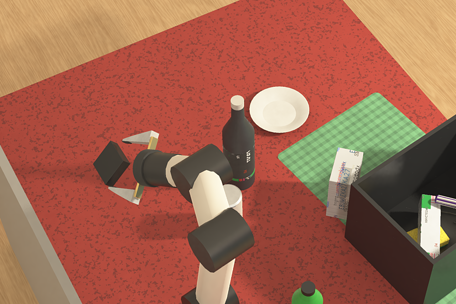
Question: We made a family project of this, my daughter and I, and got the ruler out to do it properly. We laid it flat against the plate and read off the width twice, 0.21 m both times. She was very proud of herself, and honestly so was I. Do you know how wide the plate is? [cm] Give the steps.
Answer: Actual span = 21.0 cm, as given
So the width is 21.0 cm.
